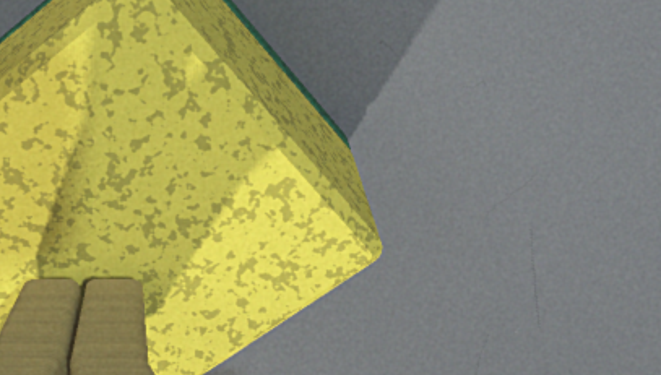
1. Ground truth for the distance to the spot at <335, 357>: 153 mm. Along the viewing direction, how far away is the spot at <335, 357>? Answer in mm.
153 mm.
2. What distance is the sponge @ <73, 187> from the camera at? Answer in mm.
97 mm.
